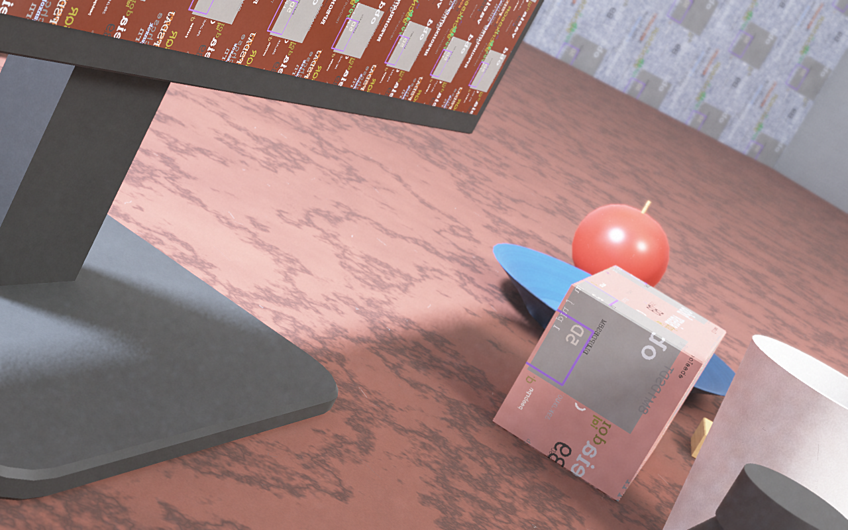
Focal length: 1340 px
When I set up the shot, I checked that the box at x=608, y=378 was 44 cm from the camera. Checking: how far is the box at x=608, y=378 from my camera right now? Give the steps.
Depth ≈ 44.0 cm (your figure)
There's nothing to calculate: the depth is 44.0 cm.
